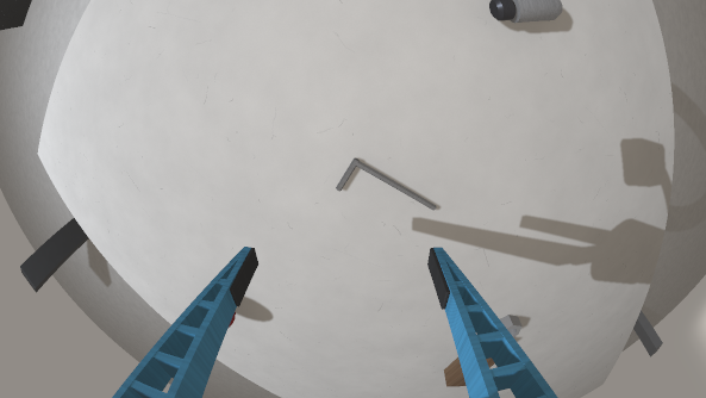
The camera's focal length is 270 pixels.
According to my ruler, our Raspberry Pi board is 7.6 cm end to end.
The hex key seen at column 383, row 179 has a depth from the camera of 19.1 cm.
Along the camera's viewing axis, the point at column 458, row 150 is 18.1 cm out.
